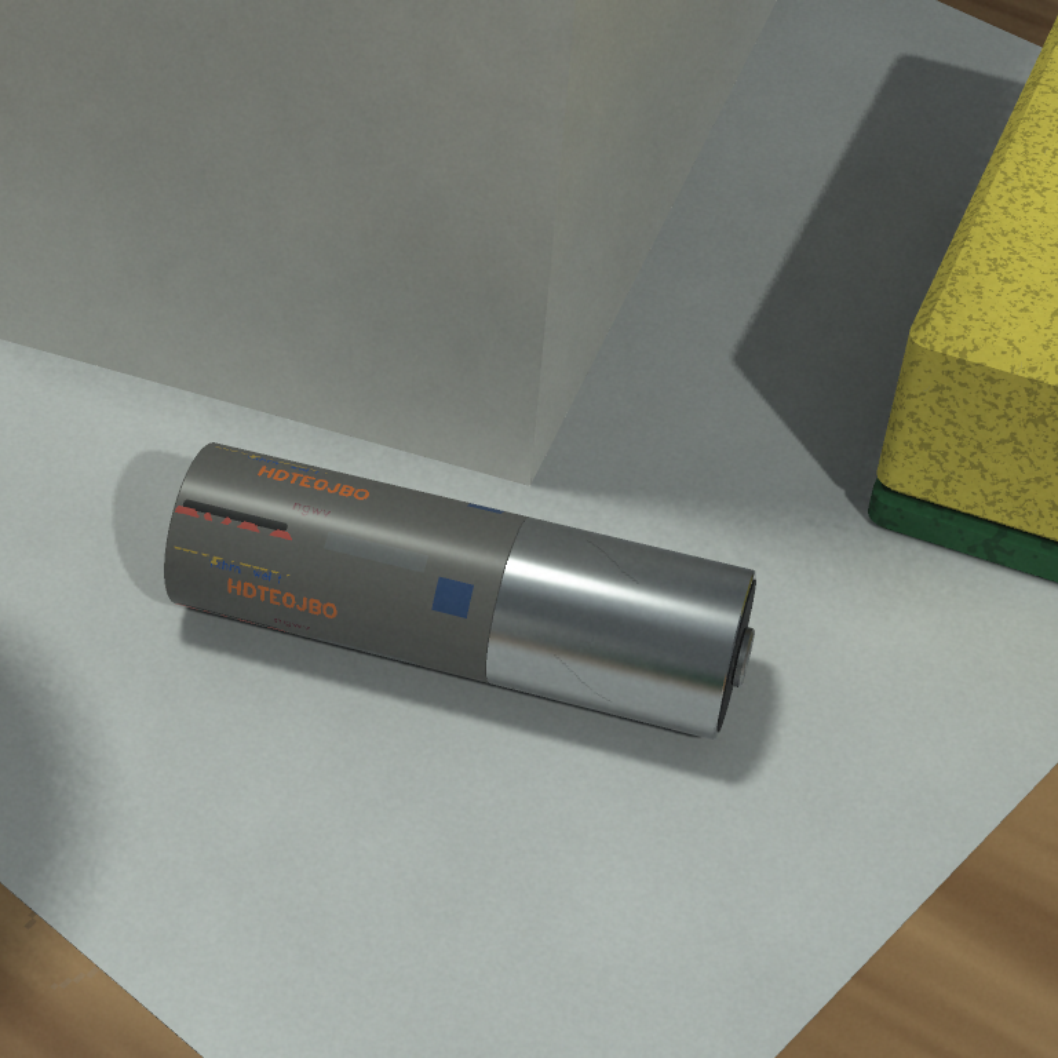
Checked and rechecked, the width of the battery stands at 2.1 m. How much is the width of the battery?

That 2.1 m doesn't fit this picture. I'd estimate 2.1 centimeters.

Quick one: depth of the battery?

27.4 centimeters

